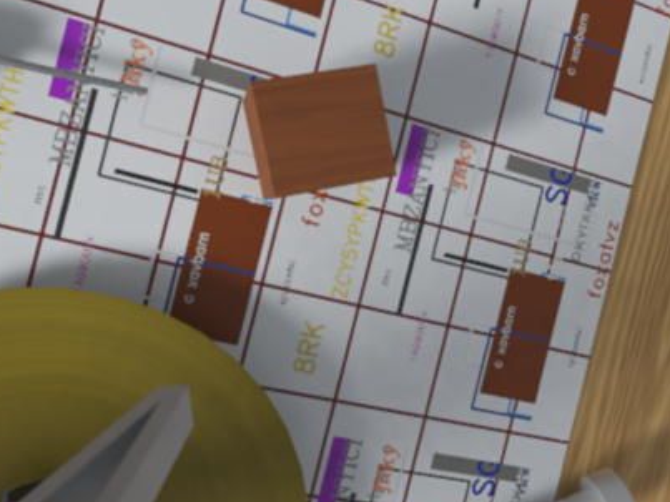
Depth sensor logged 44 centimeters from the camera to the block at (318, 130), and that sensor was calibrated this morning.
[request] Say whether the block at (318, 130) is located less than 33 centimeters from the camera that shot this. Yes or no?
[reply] No.
